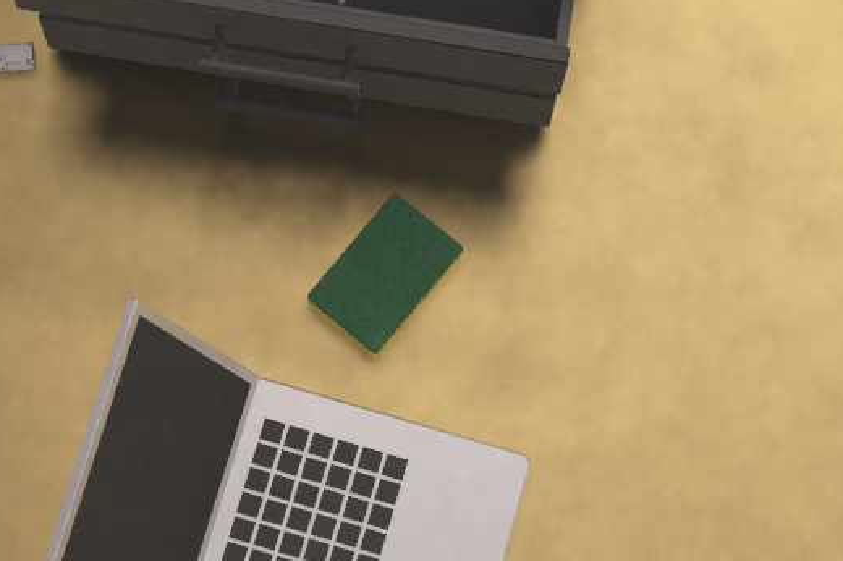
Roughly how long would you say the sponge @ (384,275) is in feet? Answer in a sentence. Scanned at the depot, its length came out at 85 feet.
Roughly 0.3 feet. The 85 feet figure must have the wrong number or unit.
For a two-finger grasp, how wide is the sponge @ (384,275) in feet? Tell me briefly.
Roughly 0.2 feet.
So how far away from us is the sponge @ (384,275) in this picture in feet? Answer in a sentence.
The depth is 8 feet.
